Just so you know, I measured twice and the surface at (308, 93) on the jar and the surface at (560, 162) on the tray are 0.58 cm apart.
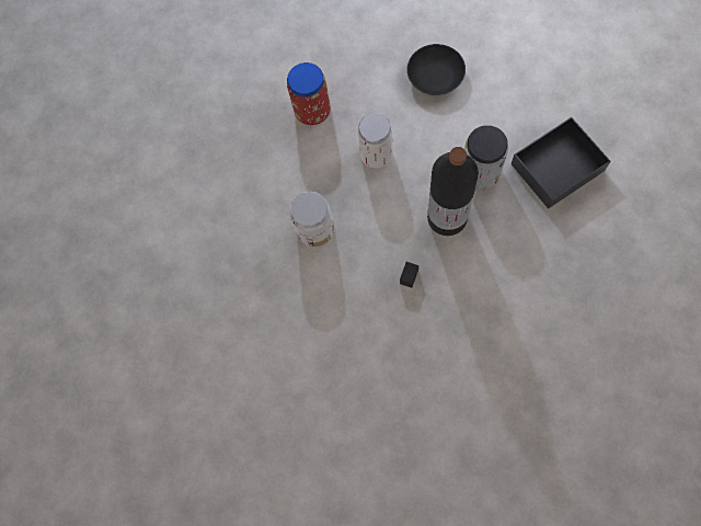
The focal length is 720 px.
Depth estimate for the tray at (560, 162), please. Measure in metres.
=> Approx. 1.6 meters
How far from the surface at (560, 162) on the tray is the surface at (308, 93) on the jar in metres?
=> It looks closer to 0.58 meters, so I'd double-check that 0.58 cm.
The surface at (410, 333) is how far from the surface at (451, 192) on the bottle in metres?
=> Approx. 0.33 meters
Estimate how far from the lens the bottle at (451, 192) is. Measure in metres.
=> Approx. 1.35 meters
